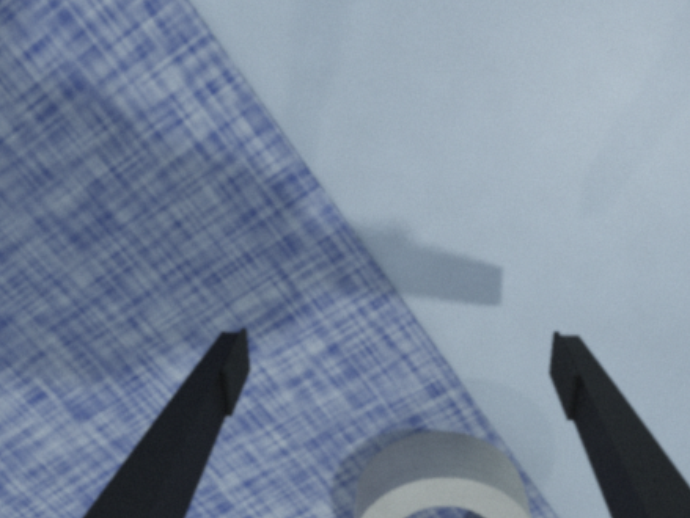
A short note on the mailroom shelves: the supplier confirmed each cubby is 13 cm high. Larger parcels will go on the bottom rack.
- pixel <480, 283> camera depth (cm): 16
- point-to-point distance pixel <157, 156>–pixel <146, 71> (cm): 2
